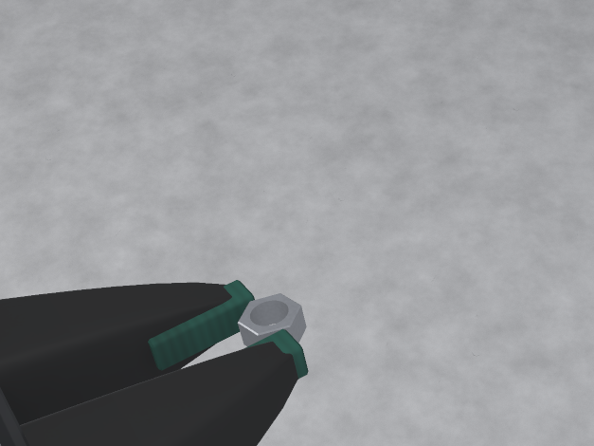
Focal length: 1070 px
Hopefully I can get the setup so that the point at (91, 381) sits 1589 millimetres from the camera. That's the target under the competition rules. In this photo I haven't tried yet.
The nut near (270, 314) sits 246 millimetres from the camera.
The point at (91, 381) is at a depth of 237 millimetres.
